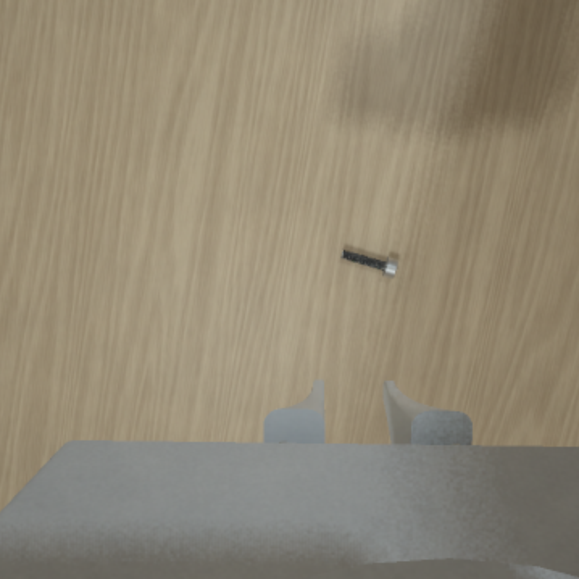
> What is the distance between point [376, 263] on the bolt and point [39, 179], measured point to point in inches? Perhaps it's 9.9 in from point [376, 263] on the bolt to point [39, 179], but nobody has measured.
10.2 in
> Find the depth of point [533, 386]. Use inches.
15.2 in
